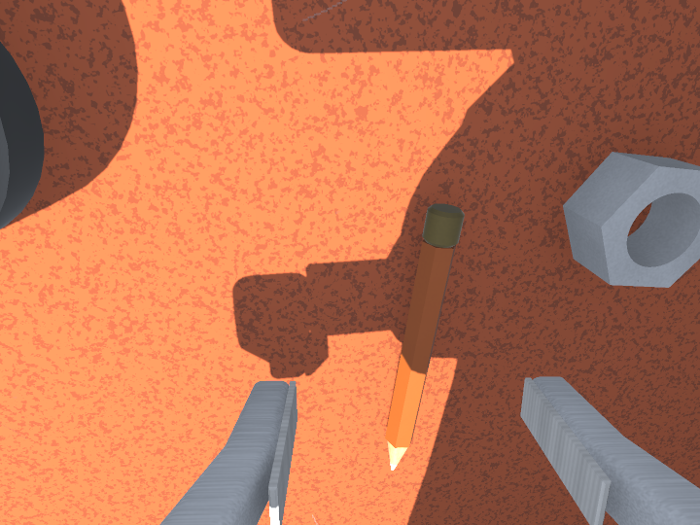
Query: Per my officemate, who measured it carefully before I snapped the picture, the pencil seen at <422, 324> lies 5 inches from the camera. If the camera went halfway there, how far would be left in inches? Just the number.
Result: 2.5
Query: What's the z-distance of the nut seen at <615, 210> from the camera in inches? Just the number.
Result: 4.4
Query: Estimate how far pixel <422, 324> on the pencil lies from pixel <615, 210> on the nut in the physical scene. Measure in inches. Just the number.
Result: 2.2
